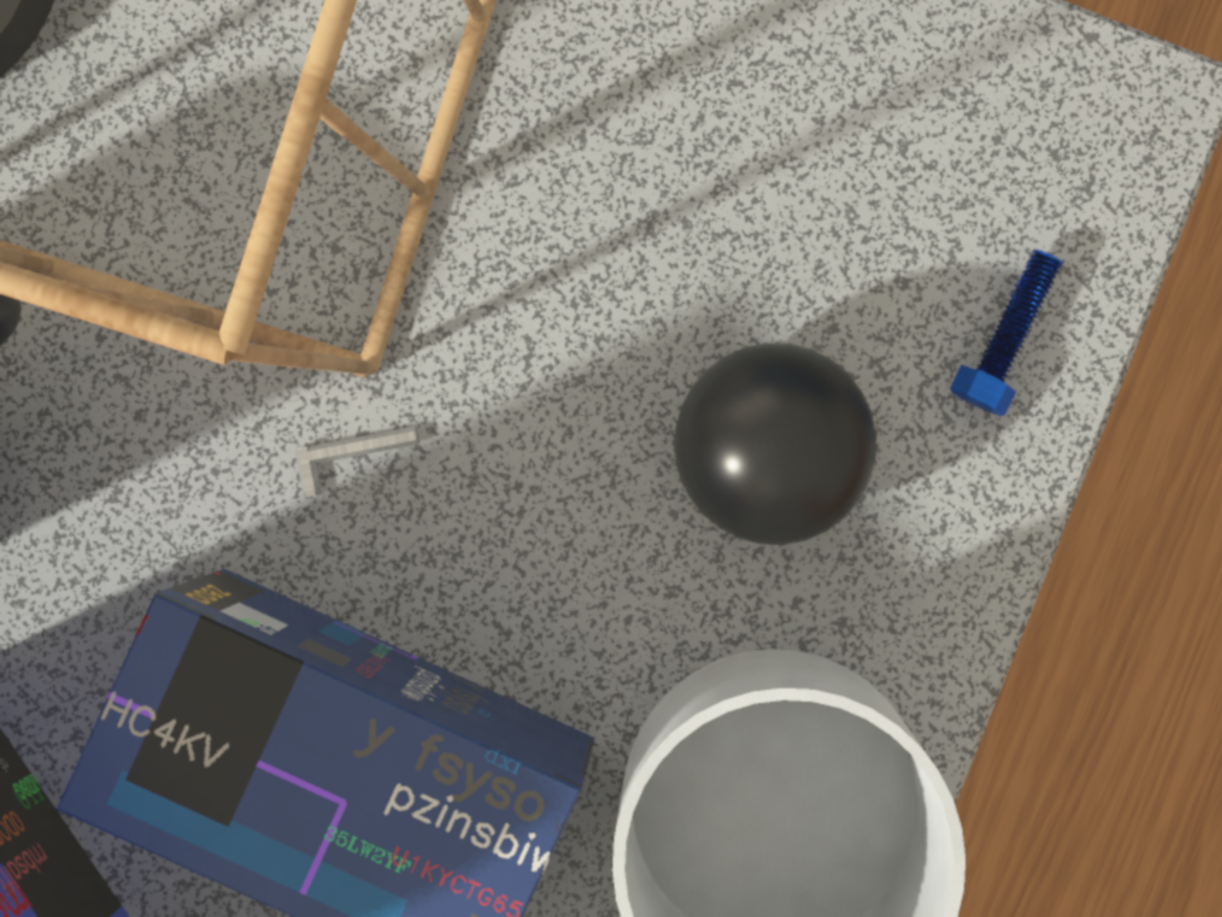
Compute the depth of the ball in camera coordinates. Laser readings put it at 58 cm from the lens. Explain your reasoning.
Depth ≈ 58.0 cm (from the question)
Answer: 58.0 cm
